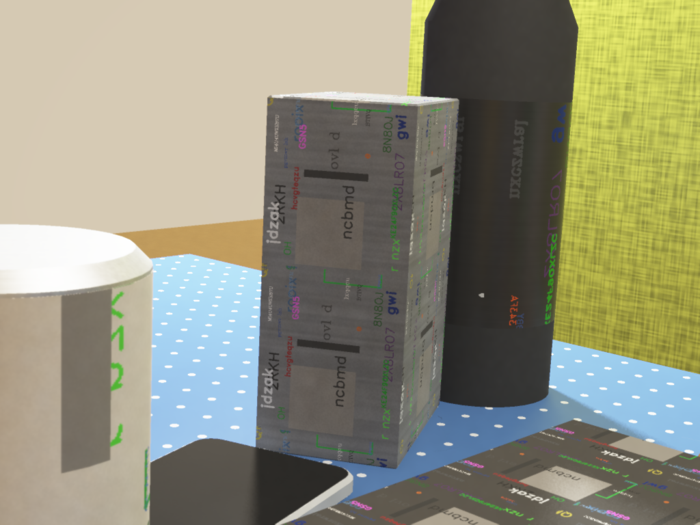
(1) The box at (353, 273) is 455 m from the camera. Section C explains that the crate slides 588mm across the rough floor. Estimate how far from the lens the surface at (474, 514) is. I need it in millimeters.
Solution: That's 350mm.
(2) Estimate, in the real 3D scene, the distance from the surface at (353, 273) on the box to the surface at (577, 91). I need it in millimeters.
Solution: I'd say 592mm.
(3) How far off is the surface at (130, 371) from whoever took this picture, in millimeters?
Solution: 244mm.
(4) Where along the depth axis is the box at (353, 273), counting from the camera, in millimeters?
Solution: It looks closer to 455mm, so I'd double-check that 455 m.
